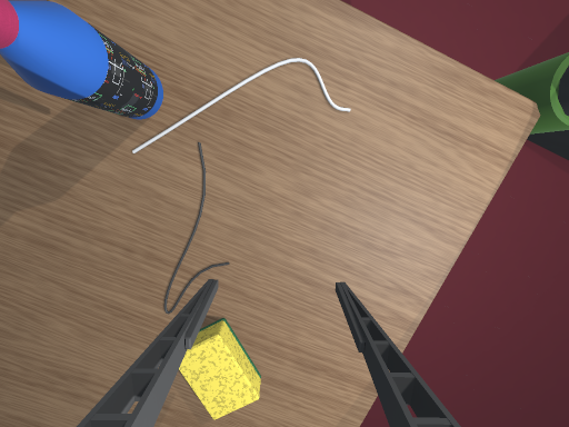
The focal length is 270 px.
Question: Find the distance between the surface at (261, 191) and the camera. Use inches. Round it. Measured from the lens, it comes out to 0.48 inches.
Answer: I think there's been a mix-up: it looks like 13 inches, not 0.48 inches.

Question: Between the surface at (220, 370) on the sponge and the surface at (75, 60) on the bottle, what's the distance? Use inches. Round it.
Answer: ~14 inches

